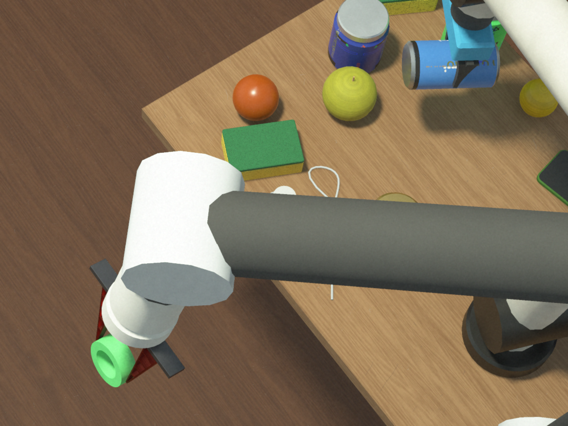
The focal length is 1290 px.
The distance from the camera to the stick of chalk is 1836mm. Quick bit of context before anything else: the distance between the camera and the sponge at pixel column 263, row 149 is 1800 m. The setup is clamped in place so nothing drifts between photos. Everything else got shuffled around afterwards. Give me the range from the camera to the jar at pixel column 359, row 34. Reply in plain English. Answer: Estimated at 1826mm.
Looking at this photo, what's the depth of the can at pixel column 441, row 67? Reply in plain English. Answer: Close to 1725mm.
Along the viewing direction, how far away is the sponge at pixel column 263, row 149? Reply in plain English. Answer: I think there's been a mix-up: it looks like 1809mm, not 1800 m.
